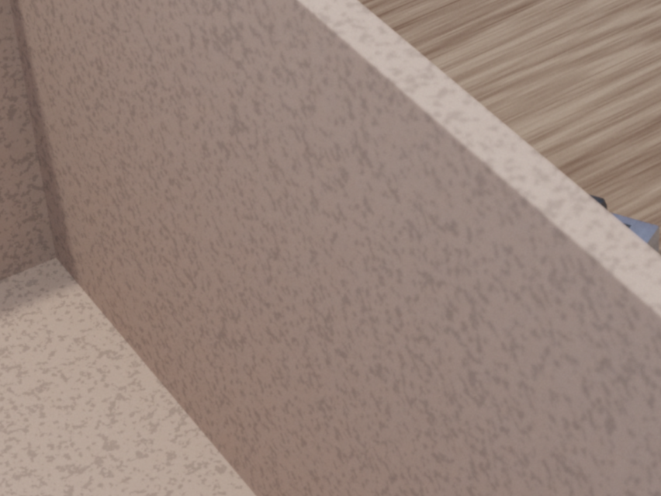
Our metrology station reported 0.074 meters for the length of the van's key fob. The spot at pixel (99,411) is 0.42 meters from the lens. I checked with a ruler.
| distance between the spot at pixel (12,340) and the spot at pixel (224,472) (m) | 0.056 |
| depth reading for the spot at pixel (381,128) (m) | 0.297 |
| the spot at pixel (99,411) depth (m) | 0.42 |
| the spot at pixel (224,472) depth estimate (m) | 0.406 |
